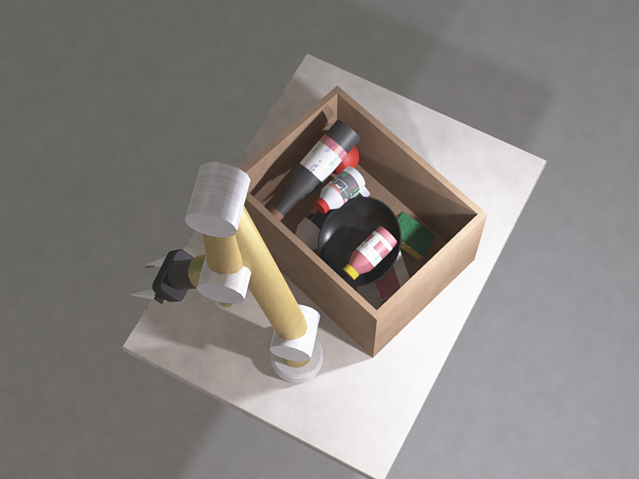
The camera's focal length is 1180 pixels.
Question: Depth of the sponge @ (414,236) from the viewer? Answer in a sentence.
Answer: The sponge @ (414,236) is at a depth of 2.38 metres.

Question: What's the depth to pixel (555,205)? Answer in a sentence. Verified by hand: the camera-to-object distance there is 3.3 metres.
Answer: The scene depth at pixel (555,205) is 3.3 metres.

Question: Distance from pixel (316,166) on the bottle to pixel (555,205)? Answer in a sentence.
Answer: Measured point to point, pixel (316,166) on the bottle and pixel (555,205) are 1.28 metres apart.

